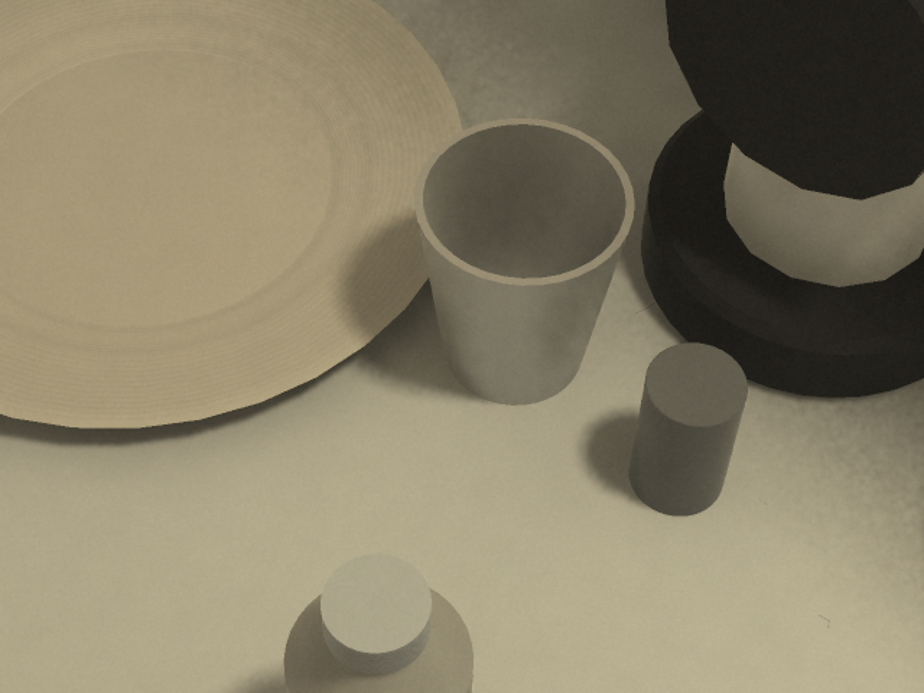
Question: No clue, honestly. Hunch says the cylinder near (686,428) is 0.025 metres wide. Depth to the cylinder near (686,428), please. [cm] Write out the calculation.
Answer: Real size ≈ 3.3 cm
Opposite edges: (639, 421), (735, 438)
Size in the image = sqrt((735 - 639)^2 + (438 - 421)^2) = 97 px
Focal length ≈ 1720 px
Depth = focal length * real size / size in the image = 1720 * 3.3 / 97 = 58.5 cm
